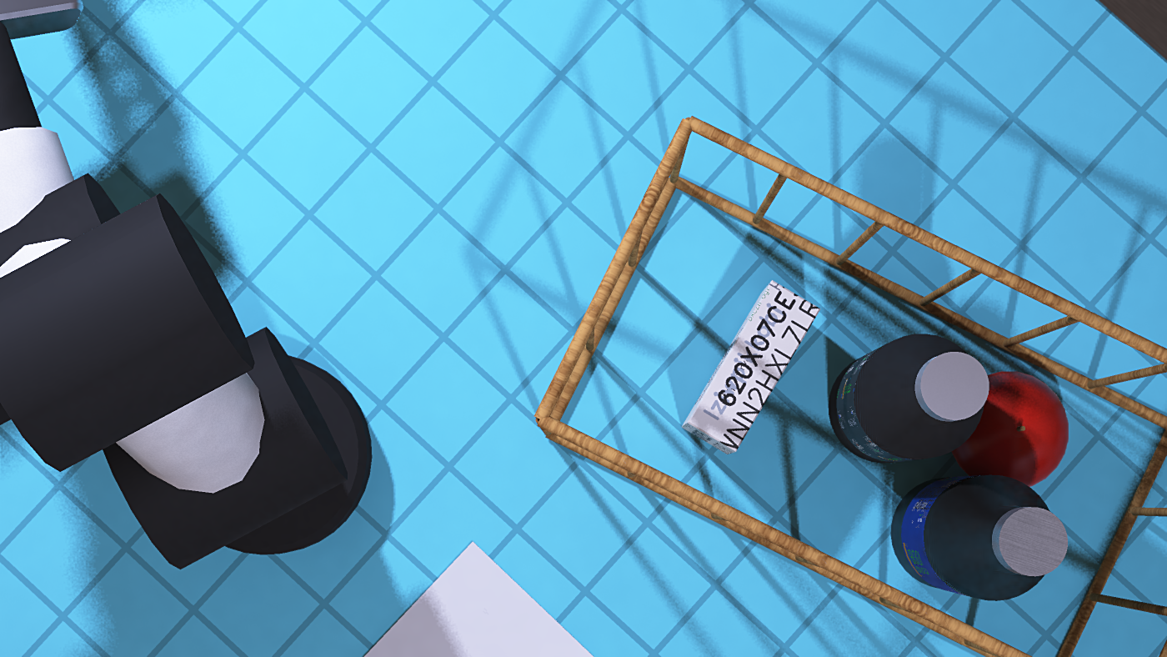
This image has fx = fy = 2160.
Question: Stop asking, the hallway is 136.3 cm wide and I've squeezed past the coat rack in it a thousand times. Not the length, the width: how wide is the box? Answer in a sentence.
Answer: The true width of the box is 3 cm.

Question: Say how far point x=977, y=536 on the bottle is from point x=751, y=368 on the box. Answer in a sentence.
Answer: The Euclidean distance from point x=977, y=536 on the bottle to point x=751, y=368 on the box measures 16.8 cm.

